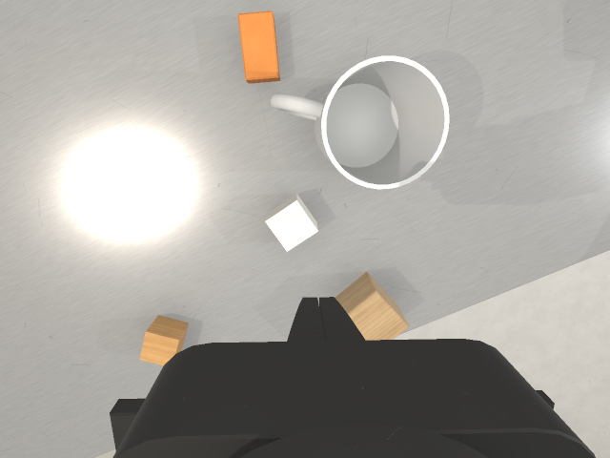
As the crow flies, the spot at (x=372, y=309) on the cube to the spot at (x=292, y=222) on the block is 4.2 in.
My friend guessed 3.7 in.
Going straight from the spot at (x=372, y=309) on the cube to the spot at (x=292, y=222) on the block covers 4.2 in.
